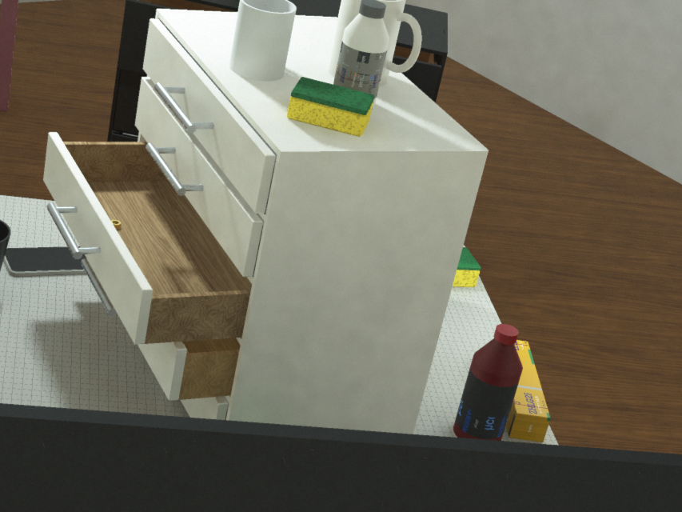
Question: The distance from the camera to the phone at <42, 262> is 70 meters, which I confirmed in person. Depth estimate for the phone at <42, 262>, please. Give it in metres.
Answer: About 2.06 meters, going by the photo. Is 70 meters a typo?

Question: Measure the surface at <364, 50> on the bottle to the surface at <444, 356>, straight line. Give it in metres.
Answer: 0.57 meters

